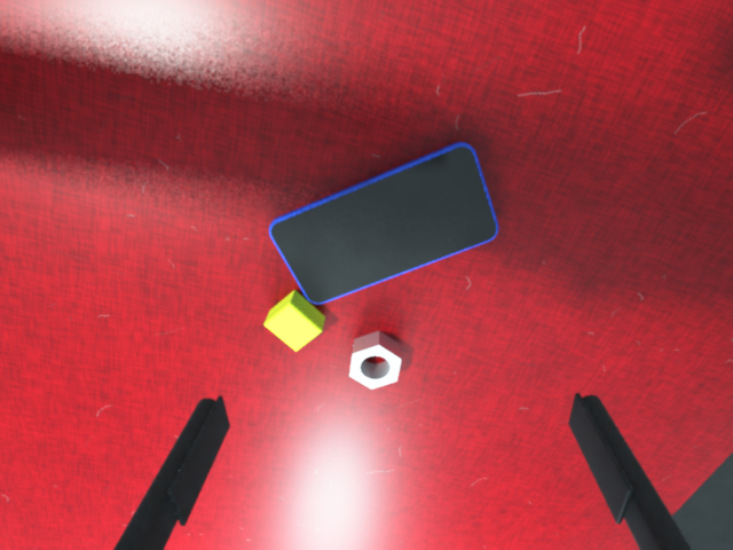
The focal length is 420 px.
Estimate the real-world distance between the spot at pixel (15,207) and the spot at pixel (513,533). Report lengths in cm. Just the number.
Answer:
55.5
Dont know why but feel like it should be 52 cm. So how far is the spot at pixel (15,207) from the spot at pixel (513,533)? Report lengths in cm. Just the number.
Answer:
55.5
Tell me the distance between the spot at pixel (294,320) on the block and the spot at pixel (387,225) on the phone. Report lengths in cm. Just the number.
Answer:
9.9
